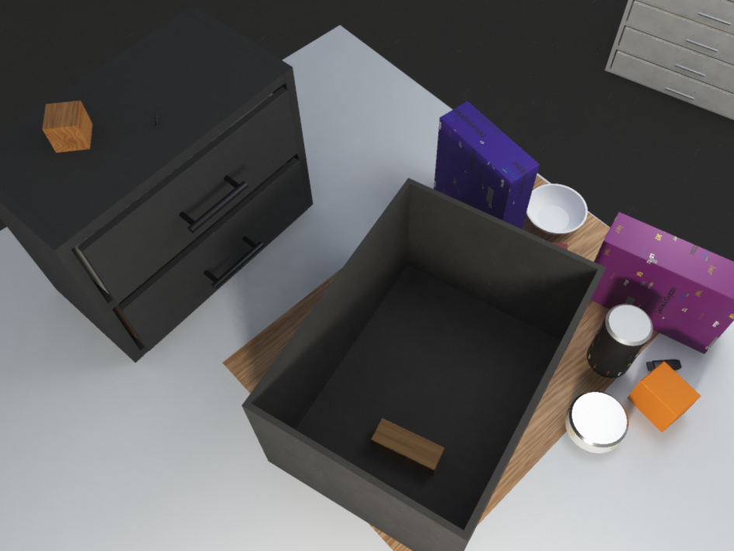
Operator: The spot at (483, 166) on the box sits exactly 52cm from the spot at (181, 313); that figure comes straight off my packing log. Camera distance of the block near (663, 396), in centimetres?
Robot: 100.6 cm
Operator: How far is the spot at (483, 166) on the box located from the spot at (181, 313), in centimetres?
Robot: 52 cm
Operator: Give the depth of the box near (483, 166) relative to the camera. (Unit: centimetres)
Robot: 107.2 cm
